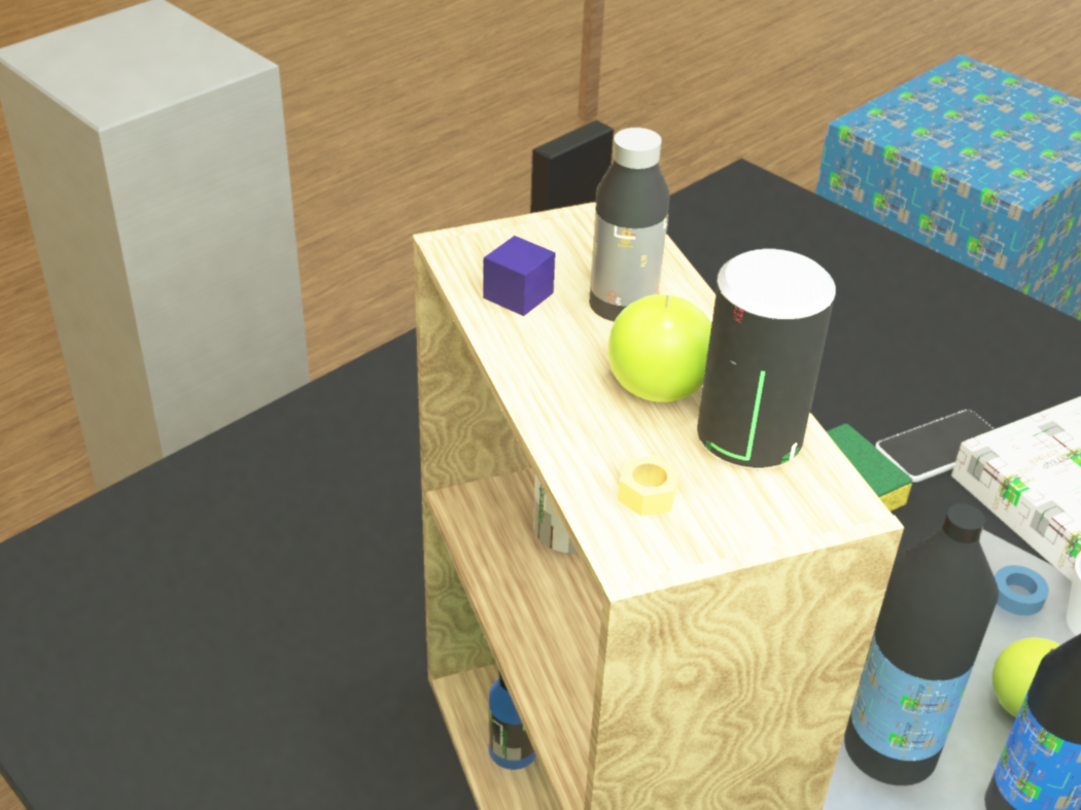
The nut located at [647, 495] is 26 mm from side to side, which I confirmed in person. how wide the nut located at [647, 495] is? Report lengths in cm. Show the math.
True span = 2.6 cm, as given
There's nothing to calculate: the width is 2.6 cm.
